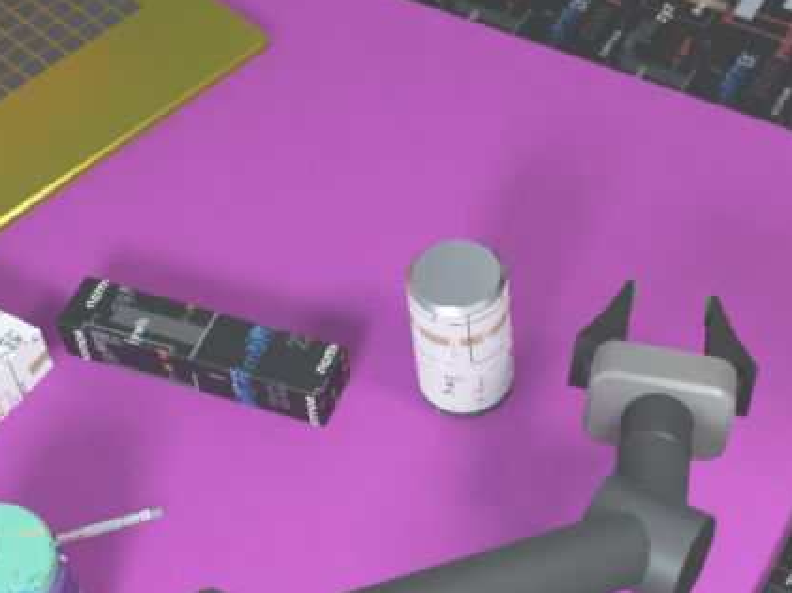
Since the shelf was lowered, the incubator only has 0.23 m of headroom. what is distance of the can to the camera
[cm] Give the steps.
Physical size ~ 6.3 cm
Edges: (413, 332), (509, 326)
Size in pixels = sqrt((509 - 413)**2 + (332 - 326)**2) = 96 px
Focal length ~ 1970 px
Distance = focal length * physical size / size in pixels = 1970 * 6.3 / 96 = 129.3 cm
